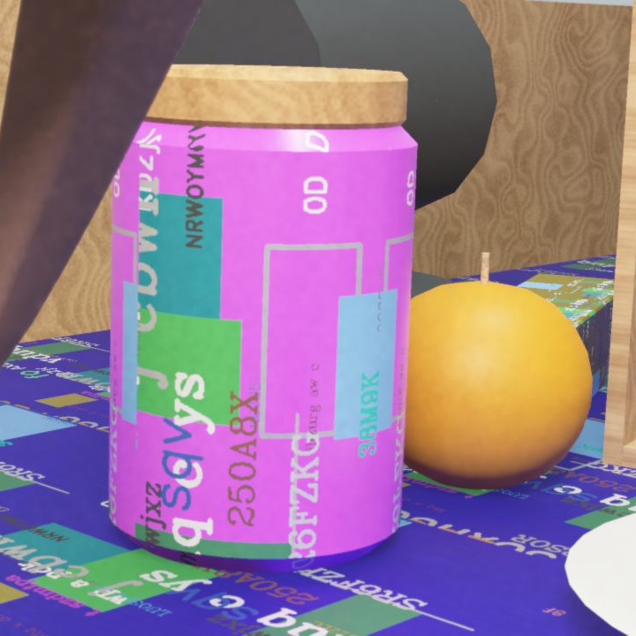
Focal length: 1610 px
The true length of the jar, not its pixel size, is 5.4 in.
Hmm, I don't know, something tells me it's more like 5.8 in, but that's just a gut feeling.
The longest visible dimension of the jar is 5.4 in.
